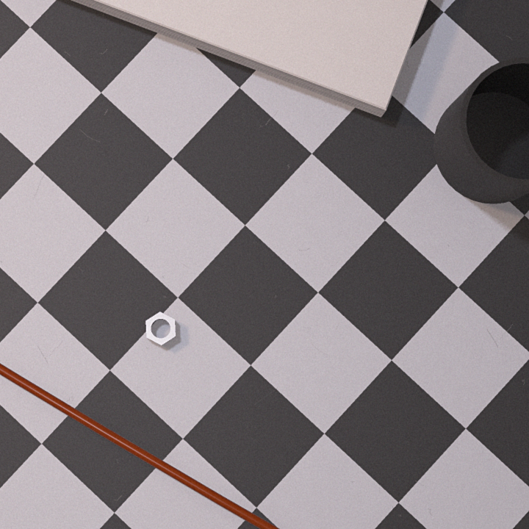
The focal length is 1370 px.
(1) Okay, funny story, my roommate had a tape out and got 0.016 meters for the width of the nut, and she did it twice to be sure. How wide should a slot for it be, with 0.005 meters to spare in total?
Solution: 0.021 meters
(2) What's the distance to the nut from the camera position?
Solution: 0.759 meters
